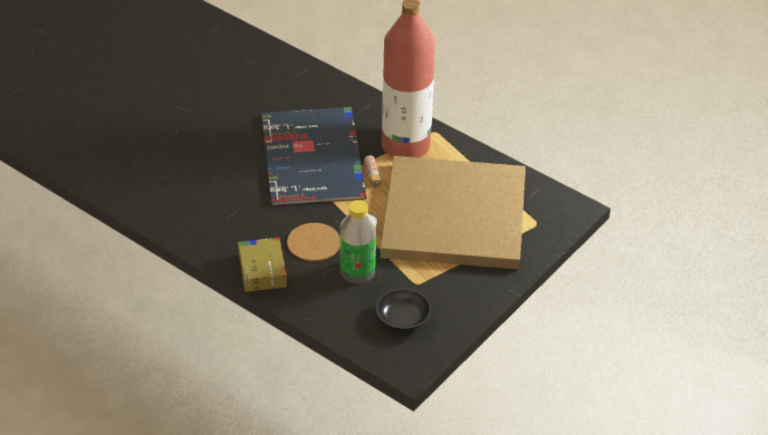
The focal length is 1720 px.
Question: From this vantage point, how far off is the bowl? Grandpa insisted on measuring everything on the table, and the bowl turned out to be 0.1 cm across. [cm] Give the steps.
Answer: 0.1 cm can't be right, so I'll go by the picture.
True size ≈ 8.8 cm
Edges: (376, 309), (430, 309)
Apparent size = 430 - 376 = 54 px
Depth = focal length × true size / apparent size = 1720 × 8.8 / 54 = 280.3 cm
